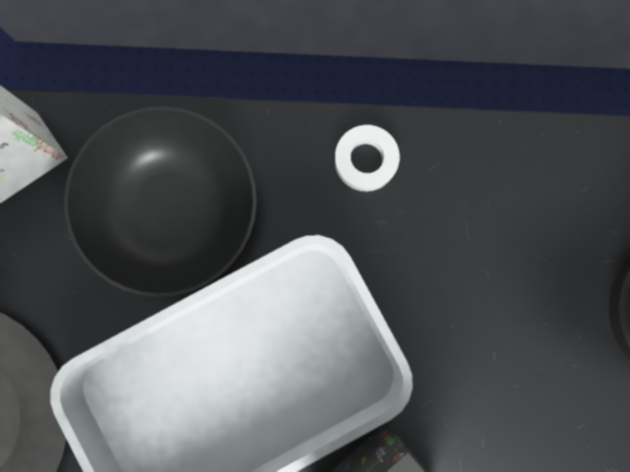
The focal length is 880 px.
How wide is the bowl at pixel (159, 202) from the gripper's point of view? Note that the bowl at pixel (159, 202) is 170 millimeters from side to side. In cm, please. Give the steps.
True size ≈ 17.0 cm (your figure)
Answer: 17.0 cm
